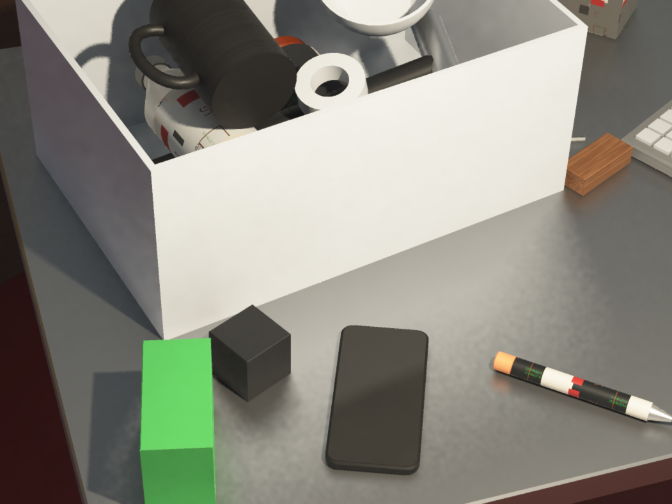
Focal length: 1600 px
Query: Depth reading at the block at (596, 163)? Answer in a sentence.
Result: It's roughly 1.376 metres from the lens.
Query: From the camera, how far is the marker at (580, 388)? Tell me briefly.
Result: Depth: 1.19 metres.
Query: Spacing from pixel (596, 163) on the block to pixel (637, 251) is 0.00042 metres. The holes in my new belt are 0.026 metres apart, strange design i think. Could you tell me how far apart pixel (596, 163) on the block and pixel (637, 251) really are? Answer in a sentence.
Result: I think there's been a mix-up: it looks like 0.097 metres, not 0.00042 metres.
